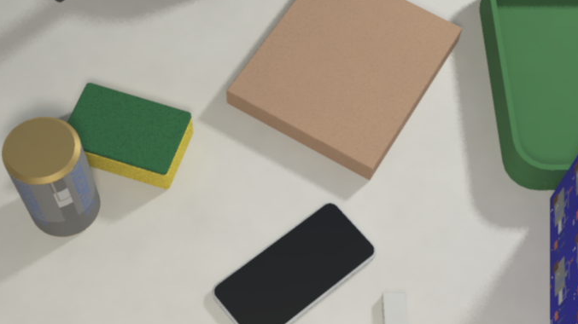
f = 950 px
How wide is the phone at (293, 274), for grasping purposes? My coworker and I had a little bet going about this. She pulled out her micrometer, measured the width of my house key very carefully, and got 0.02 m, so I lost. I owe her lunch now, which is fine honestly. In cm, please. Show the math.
Distance ≈ 89.5 cm
Opposite edges: (271, 243), (317, 302)
Size in pixels = √((317 − 271)² + (302 − 243)²) = 75 px
True size = distance × size in pixels / focal length = 89.5 × 75 / 950 = 7.1 cm
